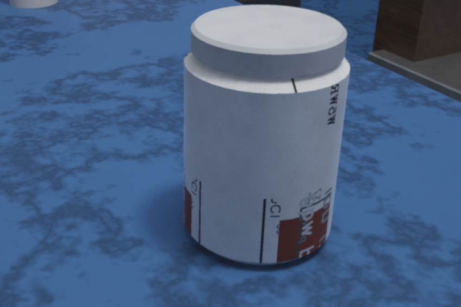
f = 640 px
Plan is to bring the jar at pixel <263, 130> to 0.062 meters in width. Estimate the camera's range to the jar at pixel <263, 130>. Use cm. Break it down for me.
Actual span ≈ 8.2 cm
Edges: (184, 134), (341, 134)
Apparent span = 341 − 184 = 157 px
Depth = focal length × actual span ÷ apparent span = 640 × 8.2 ÷ 157 = 33.4 cm
